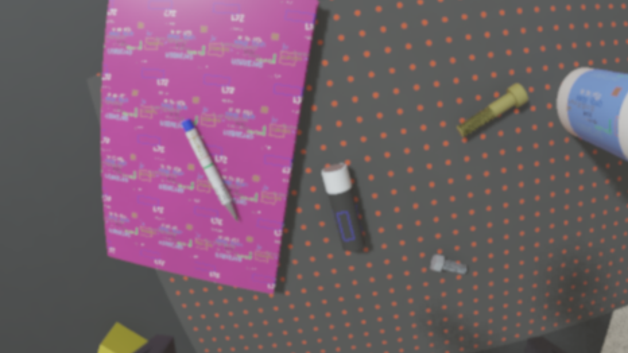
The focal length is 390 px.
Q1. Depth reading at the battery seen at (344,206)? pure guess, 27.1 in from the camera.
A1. 10.9 in

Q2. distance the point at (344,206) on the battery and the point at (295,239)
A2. 2.2 in

